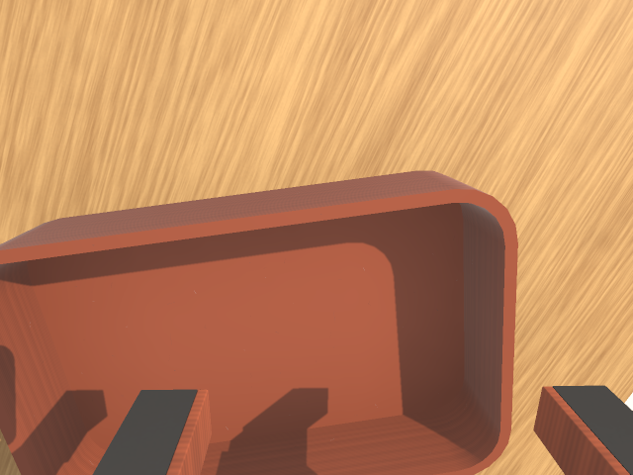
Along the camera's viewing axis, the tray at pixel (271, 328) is 149mm out.
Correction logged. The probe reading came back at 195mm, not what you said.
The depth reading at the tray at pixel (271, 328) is 195mm.
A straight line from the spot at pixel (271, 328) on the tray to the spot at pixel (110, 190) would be 93mm long.
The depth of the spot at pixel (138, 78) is 162mm.
